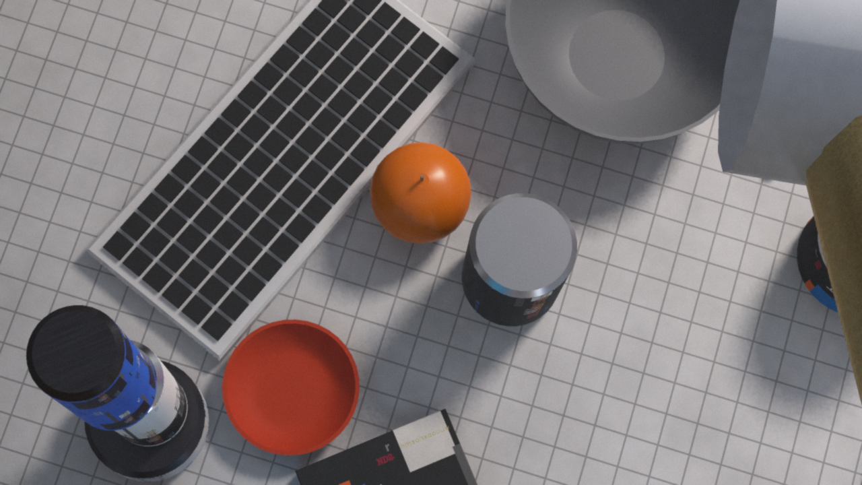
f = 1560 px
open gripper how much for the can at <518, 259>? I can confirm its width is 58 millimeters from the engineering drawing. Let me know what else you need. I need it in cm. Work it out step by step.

True span = 5.8 cm (as stated)
So the width is 5.8 cm.
